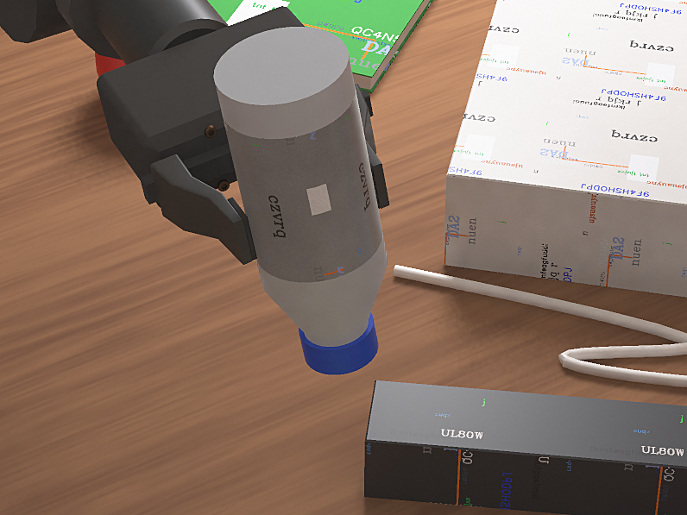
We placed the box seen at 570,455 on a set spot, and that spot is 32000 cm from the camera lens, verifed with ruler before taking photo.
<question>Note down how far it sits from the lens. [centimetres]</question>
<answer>That 32000 cm doesn't fit this picture. I'd estimate 111.9 cm.</answer>
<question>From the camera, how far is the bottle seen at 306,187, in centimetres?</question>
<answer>88 cm</answer>
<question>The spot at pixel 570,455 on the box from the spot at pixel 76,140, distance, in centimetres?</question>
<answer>39.5 cm</answer>
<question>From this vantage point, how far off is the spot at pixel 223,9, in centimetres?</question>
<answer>145.6 cm</answer>
